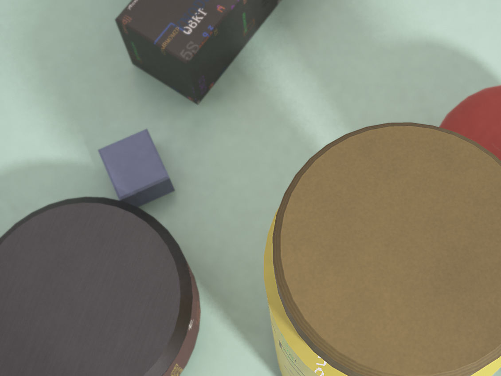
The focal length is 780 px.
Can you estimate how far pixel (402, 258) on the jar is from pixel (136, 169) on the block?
173 mm

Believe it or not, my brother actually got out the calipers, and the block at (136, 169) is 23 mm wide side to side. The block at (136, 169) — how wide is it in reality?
23 mm

